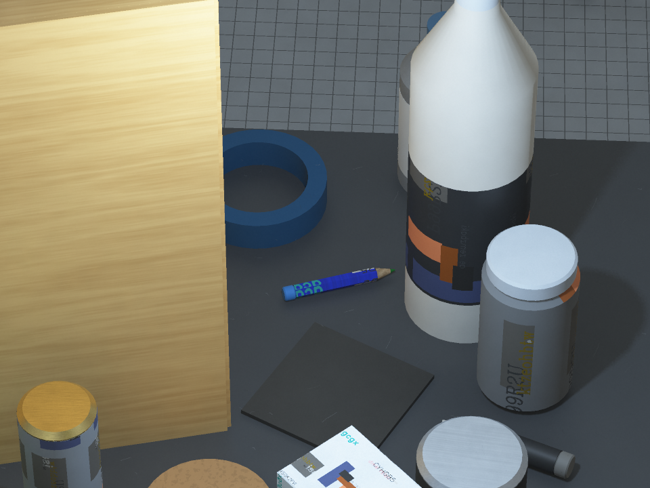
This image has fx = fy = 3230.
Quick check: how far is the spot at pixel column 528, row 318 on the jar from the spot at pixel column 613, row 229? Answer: I get 0.23 metres.
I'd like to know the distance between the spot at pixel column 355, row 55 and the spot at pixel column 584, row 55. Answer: It comes to 0.28 metres.
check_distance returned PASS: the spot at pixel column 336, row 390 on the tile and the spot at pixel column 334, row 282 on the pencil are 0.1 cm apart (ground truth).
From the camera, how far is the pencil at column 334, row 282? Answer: Roughly 2.38 metres from the viewpoint.
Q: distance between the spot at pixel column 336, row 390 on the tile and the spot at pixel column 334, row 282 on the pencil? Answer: I think there's been a mix-up: it looks like 0.1 metres, not 0.1 cm.
